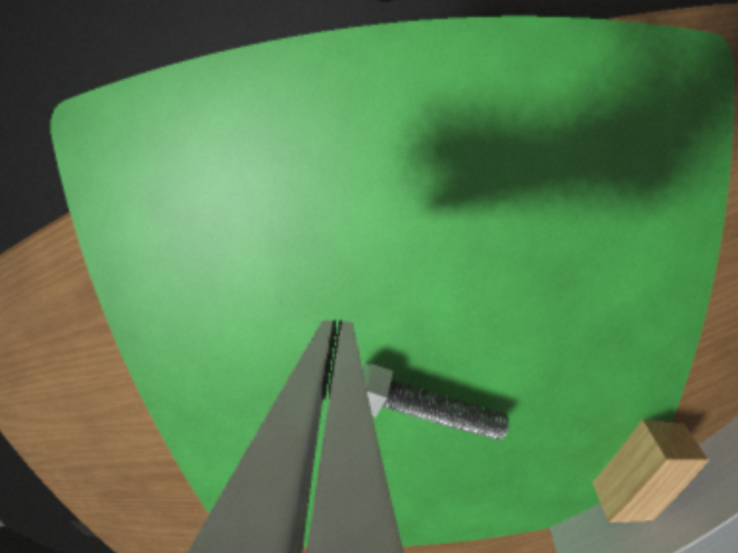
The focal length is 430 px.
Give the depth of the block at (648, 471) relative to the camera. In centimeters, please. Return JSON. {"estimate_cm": 21.3}
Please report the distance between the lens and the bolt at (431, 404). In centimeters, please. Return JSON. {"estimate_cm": 21}
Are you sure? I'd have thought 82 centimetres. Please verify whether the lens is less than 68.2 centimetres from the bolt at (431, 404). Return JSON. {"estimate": true}
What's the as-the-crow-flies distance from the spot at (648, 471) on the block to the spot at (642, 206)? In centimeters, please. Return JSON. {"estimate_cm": 16.9}
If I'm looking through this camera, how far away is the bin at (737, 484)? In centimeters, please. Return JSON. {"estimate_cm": 20.2}
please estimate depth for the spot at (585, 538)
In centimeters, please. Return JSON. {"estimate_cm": 26.2}
